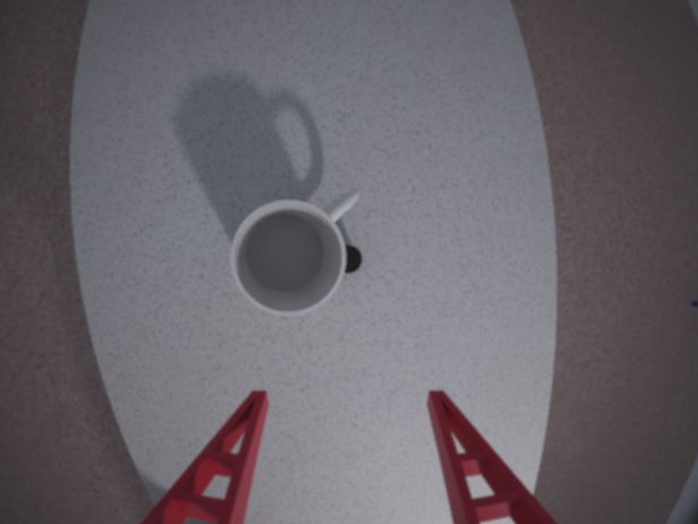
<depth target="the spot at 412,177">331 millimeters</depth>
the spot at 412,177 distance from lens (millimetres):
331
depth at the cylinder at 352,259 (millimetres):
298
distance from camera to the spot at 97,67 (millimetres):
249
